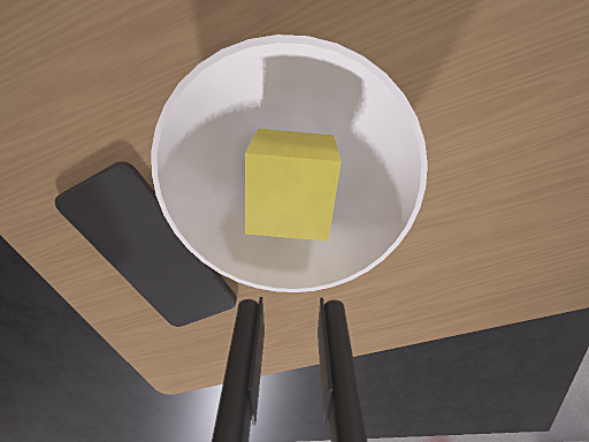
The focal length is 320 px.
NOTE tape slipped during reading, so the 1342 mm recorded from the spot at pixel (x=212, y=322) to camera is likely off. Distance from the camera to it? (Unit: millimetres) 302 mm
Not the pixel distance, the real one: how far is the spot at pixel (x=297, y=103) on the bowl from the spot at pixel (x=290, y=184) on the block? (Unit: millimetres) 59 mm
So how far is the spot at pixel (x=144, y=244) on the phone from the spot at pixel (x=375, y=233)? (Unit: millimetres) 176 mm
